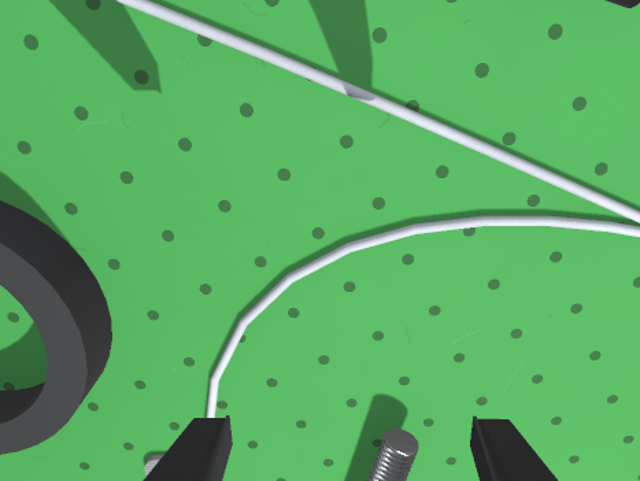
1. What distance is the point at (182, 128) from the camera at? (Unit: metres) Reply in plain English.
0.195 m from the camera.
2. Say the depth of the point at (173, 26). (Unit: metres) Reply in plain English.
Somewhere near 0.183 m.
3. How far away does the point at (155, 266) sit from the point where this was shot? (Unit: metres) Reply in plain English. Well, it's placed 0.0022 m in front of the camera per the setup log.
That 0.0022 m doesn't fit this picture. I'd estimate 0.216 m.
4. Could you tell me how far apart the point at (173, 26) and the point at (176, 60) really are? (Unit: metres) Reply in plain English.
The distance is about 0.01 m.
